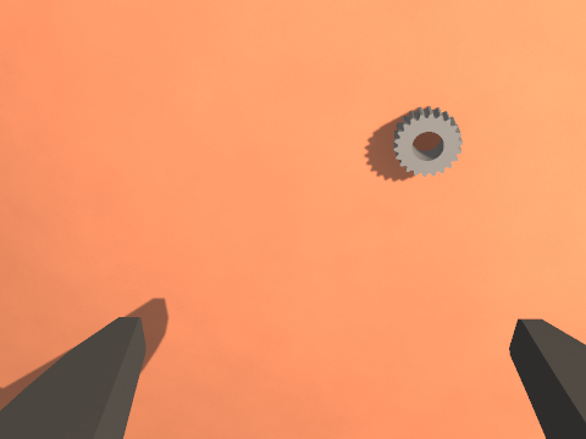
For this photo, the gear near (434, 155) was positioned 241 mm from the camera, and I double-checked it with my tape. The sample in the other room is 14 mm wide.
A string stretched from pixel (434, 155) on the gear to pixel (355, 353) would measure 127 mm.
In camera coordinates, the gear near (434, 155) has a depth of 241 mm.
